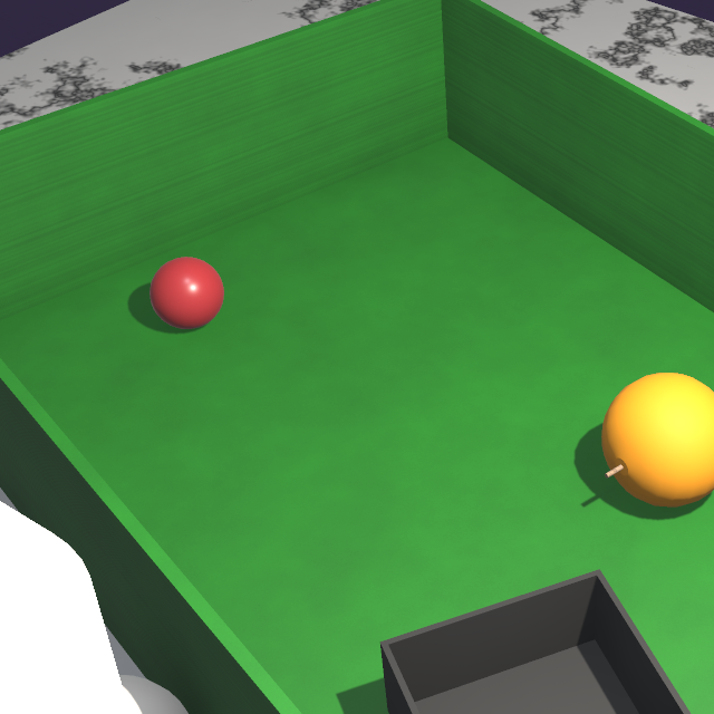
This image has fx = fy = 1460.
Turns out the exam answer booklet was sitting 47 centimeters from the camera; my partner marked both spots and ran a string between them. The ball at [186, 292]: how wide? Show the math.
Depth ≈ 84.9 cm
Endpoints: (150, 292), (223, 292)
Size in pixels = 223 − 150 = 73 px
True size = depth × size in pixels ÷ focal length = 84.9 × 73 ÷ 1460 = 4.2 cm
